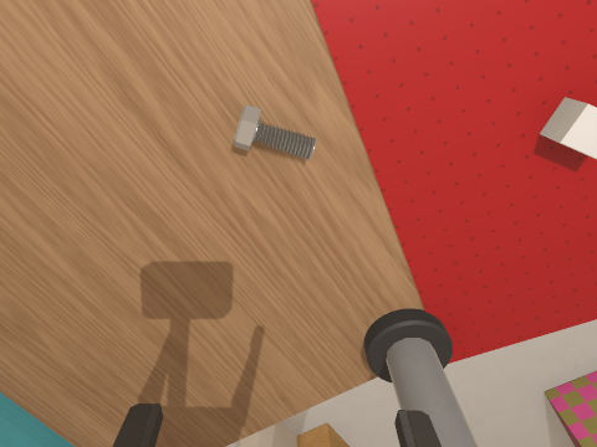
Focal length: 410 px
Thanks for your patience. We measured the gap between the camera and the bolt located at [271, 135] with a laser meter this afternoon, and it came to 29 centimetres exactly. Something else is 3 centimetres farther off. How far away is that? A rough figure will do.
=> 32 centimetres
